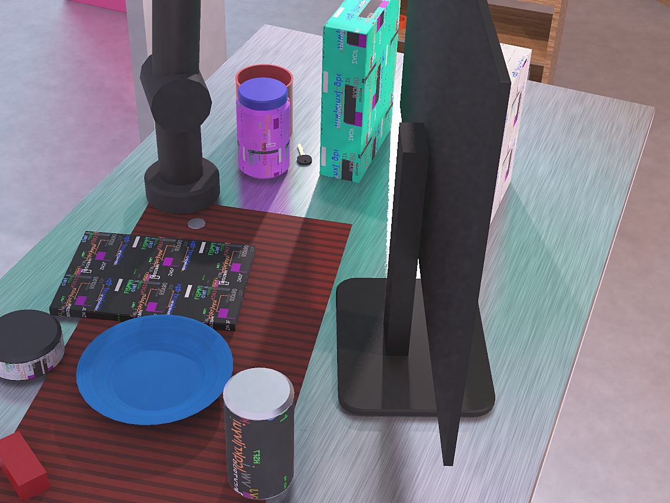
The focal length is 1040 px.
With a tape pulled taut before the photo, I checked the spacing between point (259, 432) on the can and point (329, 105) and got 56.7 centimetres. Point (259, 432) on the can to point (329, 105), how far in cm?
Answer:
56.7
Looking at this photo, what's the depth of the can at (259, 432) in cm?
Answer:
94.7
